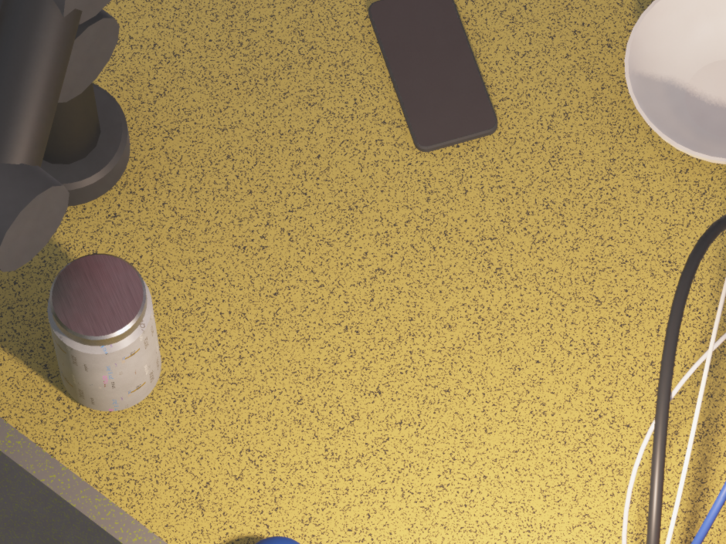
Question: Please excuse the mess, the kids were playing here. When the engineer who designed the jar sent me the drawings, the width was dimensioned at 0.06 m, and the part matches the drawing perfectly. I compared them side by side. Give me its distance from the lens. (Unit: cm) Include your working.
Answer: True size ~ 6.0 cm (as stated)
Opposite edges: (53, 340), (155, 324)
Apparent size = sqrt((155 - 53)**2 + (340 - 324)**2) = 103 px
Focal length ~ 3890 px
Depth = focal length * true size / apparent size = 3890 * 6.0 / 103 = 226.6 cm
